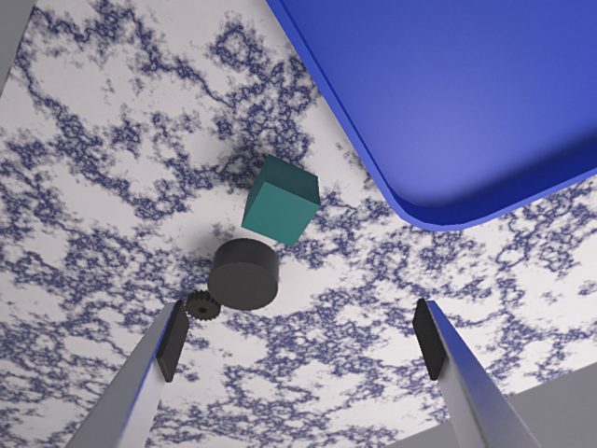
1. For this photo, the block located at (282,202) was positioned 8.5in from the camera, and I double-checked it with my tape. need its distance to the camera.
8.5in
